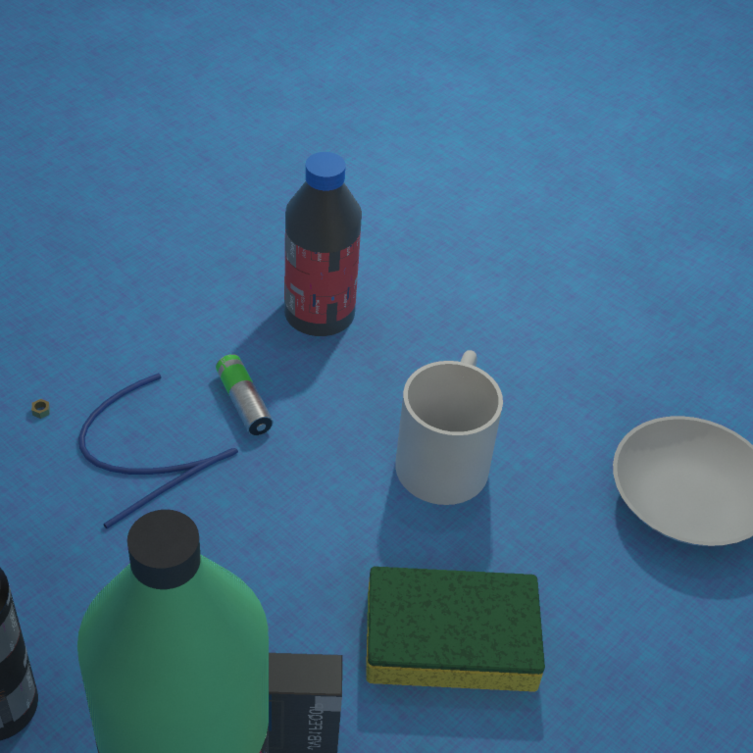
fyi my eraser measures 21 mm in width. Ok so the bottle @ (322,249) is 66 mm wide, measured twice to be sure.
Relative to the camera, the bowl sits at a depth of 1119 mm.
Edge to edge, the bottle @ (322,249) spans 66 mm.
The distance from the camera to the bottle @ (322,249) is 1144 mm.
